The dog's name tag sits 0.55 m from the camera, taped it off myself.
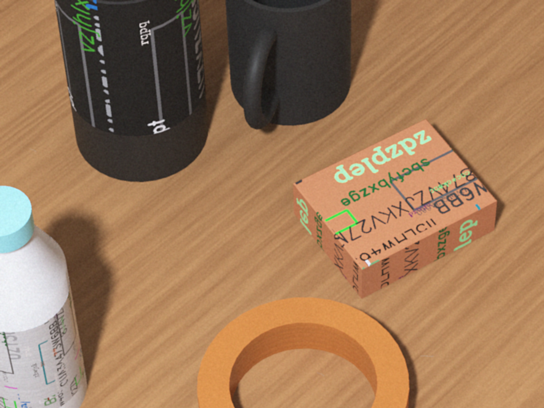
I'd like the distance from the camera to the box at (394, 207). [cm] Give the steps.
True size ≈ 9.2 cm
Edges: (319, 245), (468, 168)
Apparent size = sqrt((468 - 319)^2 + (245 - 168)^2) = 168 px
Focal length ≈ 2110 px
Depth = focal length * true size / apparent size = 2110 * 9.2 / 168 = 115.5 cm
